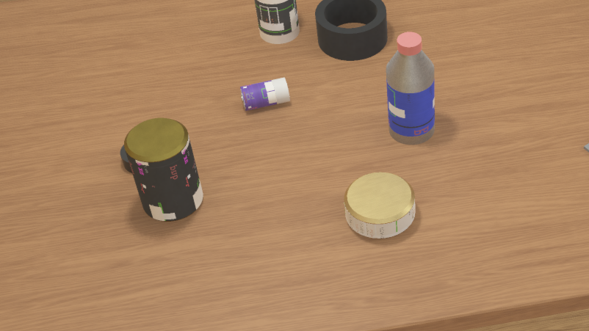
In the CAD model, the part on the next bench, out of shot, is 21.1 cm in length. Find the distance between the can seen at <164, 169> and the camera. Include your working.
Actual size ≈ 7.1 cm
Edges: (134, 177), (194, 162)
Size in the image = √((194 − 134)² + (177 − 162)²) = 62 px
Focal length ≈ 1020 px
Distance = focal length × actual size ÷ size in the image = 1020 × 7.1 ÷ 62 = 116.8 cm
